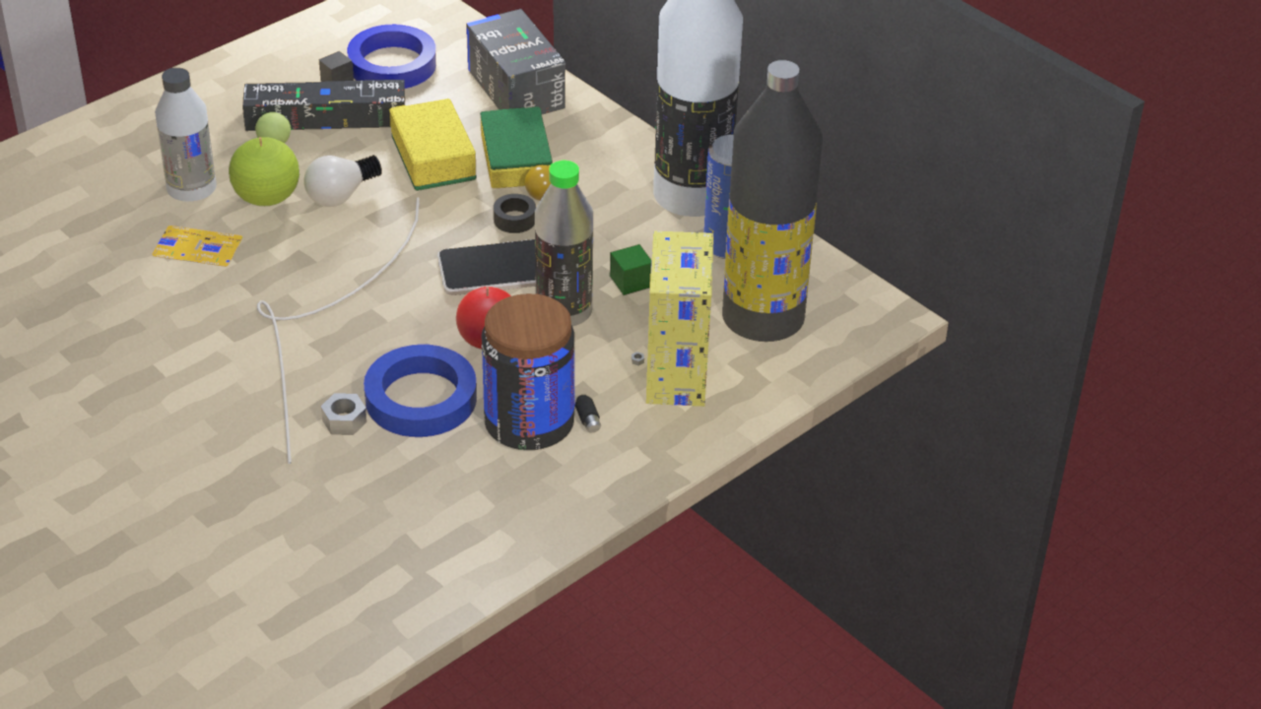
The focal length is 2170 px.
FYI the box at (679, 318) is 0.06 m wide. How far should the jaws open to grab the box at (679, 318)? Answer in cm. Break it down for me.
Physical size: about 6.0 cm (your figure)
No estimate is needed, so the answer is 6.0 cm.
